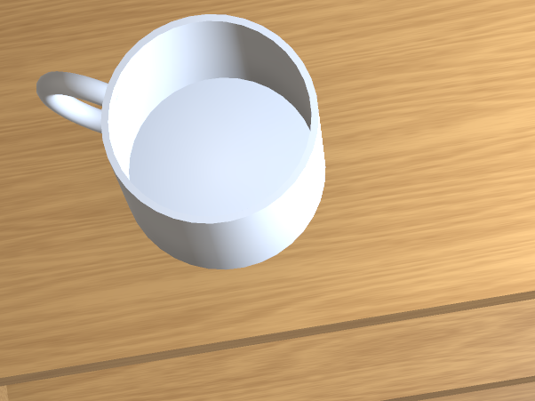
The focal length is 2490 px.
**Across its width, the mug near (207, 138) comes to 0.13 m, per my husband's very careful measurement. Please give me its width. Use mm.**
The mug near (207, 138) measures 130 millimeters across.

